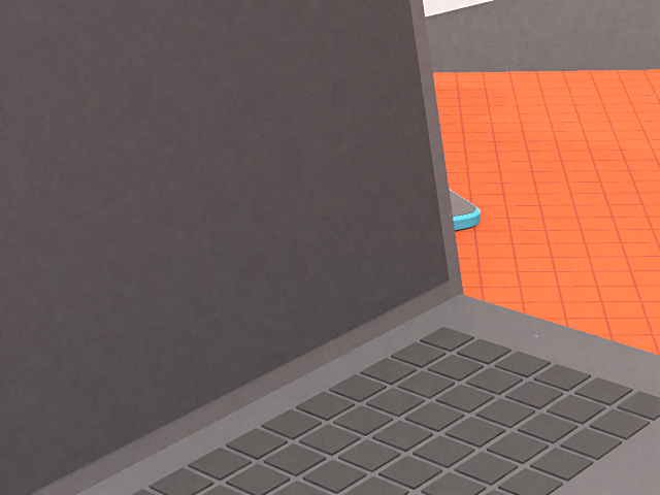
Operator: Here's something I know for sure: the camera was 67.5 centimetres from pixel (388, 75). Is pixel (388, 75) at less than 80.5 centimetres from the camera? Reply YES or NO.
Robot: YES
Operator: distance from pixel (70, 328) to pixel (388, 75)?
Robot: It comes to 18.8 centimetres.
